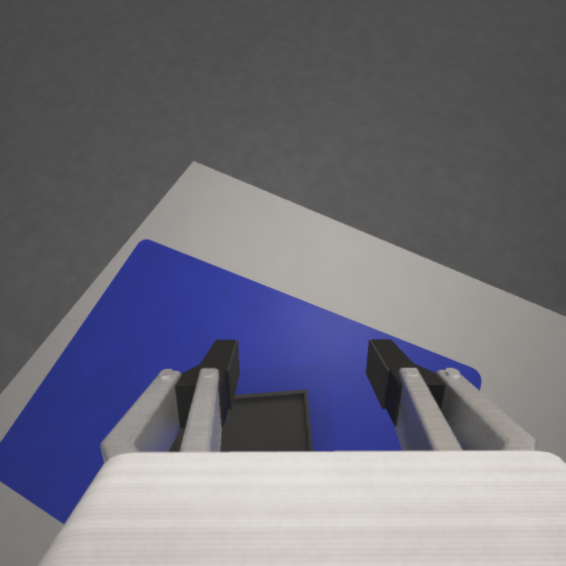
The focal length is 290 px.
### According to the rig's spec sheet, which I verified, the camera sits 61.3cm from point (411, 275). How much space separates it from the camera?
61.3cm.

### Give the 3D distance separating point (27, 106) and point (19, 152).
49.5cm.

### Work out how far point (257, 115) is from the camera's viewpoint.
216.6cm.

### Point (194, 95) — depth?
228.6cm.

